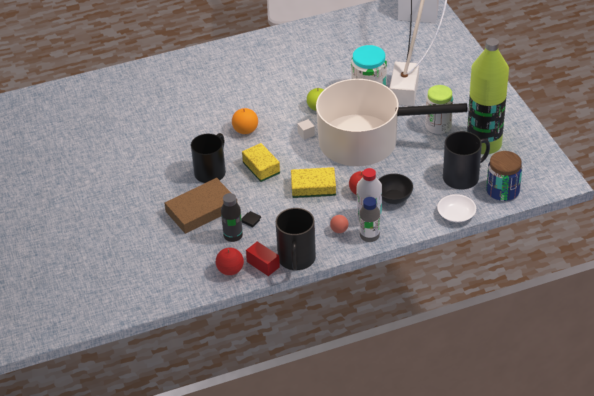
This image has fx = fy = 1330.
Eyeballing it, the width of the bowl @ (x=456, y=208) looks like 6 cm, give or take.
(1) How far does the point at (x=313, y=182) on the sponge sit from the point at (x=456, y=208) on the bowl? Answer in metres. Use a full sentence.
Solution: Measured in 3D, the distance from the point at (x=456, y=208) on the bowl to the point at (x=313, y=182) on the sponge is 0.34 meters.
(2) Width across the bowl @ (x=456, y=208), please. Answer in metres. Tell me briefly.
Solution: For the bowl @ (x=456, y=208), the width is 0.09 meters.
